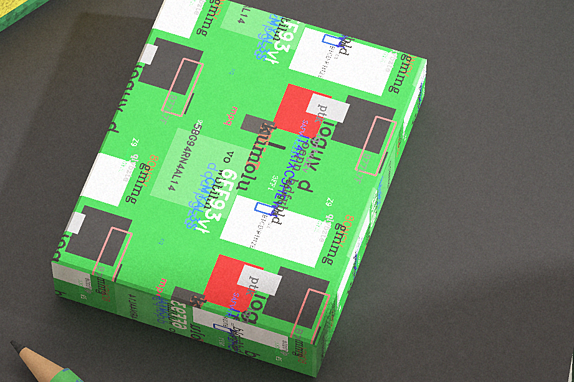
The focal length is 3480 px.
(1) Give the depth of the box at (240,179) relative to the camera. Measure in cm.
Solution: Close to 93.7 centimetres.
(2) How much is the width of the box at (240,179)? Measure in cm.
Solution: The box at (240,179): about 7.7 centimetres.
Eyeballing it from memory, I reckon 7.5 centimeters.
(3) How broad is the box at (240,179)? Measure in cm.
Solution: About 7.7 centimetres across.
